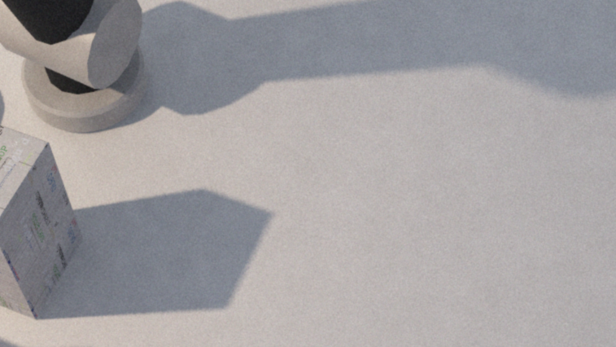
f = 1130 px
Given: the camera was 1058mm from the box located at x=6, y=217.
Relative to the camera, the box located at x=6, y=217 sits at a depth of 1058mm.
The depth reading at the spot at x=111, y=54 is 1257mm.
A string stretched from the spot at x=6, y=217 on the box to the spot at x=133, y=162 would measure 267mm.
